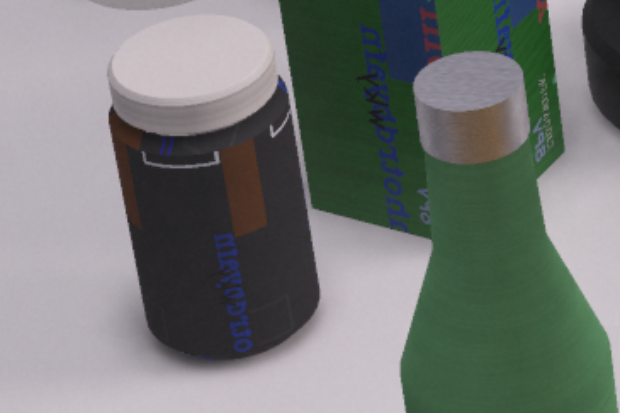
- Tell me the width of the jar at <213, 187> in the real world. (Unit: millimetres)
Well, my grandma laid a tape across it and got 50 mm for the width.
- 50 mm.
